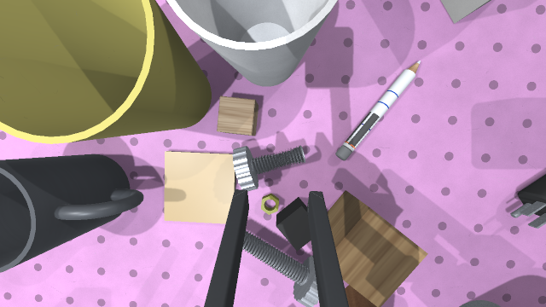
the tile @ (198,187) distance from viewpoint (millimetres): 191
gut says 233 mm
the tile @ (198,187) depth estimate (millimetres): 191
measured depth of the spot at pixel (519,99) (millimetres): 183
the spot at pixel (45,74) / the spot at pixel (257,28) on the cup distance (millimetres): 150
